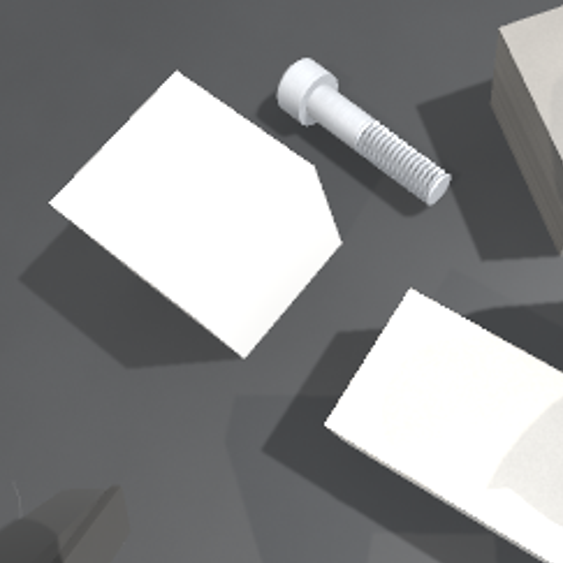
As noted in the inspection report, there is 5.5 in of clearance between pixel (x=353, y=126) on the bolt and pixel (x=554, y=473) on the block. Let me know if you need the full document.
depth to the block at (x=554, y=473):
6.6 in
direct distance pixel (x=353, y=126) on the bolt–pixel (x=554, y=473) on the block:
5.5 in
